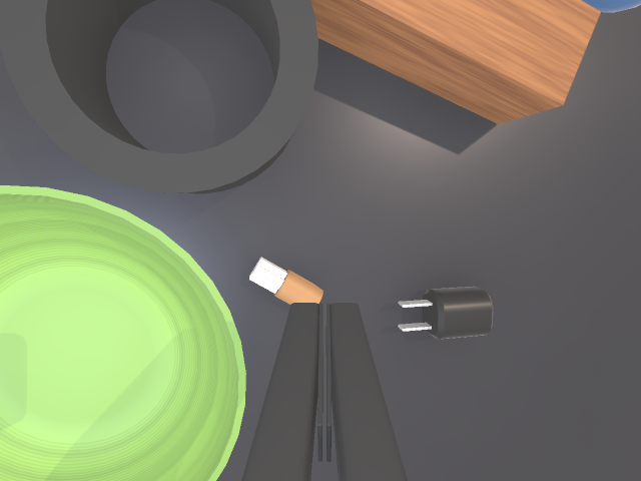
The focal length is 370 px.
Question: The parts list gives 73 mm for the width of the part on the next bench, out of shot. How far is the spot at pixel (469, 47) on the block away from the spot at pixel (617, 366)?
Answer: 222 mm

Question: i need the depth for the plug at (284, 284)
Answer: 178 mm

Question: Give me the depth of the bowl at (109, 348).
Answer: 176 mm

